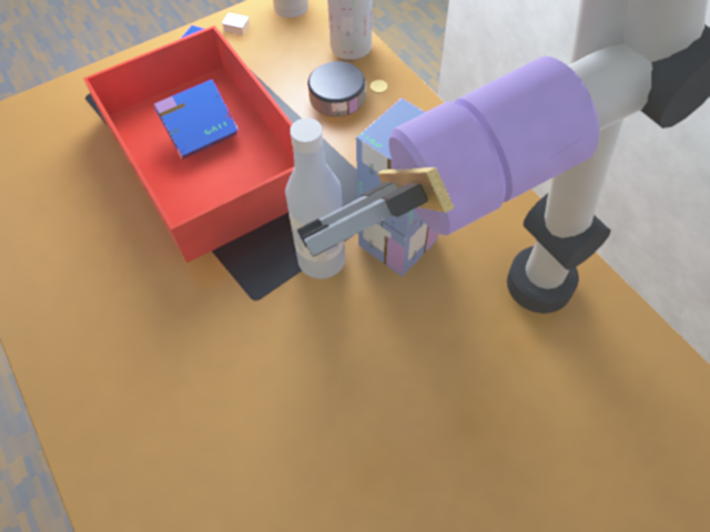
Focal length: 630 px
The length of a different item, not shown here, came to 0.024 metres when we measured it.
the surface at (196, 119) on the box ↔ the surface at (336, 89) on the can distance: 0.201 metres.
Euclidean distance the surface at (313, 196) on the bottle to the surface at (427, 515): 0.344 metres.
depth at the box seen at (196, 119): 0.862 metres.
